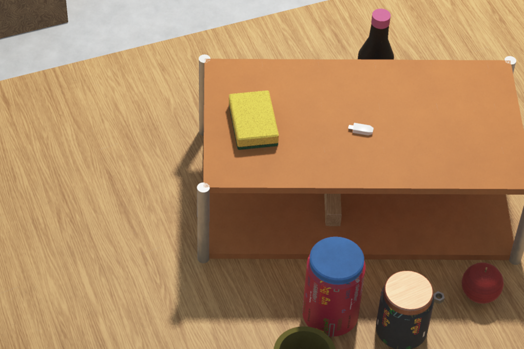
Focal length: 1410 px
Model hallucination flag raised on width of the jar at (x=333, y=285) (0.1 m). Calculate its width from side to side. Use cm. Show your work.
Distance ≈ 208.0 cm
Endpoints: (305, 282), (362, 290)
Size in the image = √((362 − 305)² + (290 − 282)²) = 58 px
Physical size = distance × size in the image ÷ focal length = 208.0 × 58 ÷ 1410 = 8.6 cm
